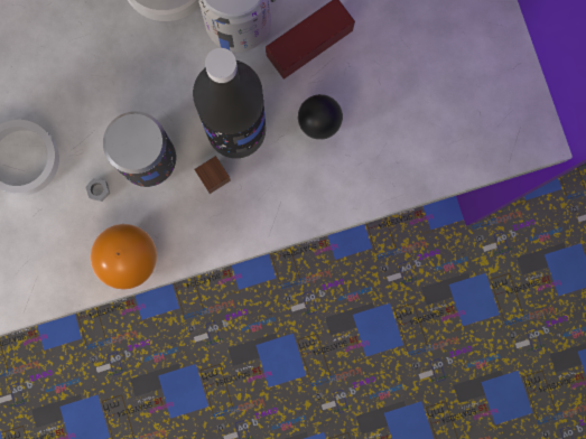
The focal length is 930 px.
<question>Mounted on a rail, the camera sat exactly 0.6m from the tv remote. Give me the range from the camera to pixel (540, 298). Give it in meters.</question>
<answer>1.887</answer>
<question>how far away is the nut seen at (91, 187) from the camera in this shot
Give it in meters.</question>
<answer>1.171</answer>
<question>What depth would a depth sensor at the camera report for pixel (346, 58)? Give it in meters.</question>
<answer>1.205</answer>
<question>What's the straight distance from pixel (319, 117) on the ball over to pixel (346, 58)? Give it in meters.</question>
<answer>0.112</answer>
